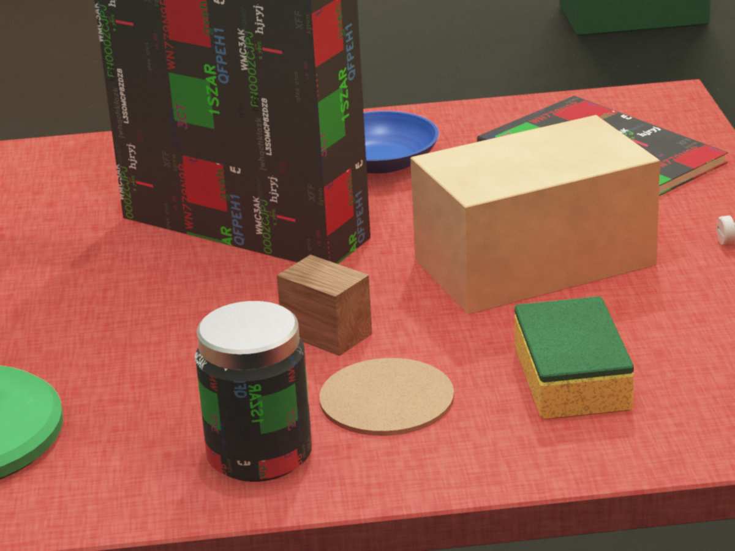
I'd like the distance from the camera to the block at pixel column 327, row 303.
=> 125.7 cm
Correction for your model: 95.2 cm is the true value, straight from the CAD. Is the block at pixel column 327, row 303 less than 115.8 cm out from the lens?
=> yes
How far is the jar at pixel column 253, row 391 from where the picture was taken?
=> 83.5 cm
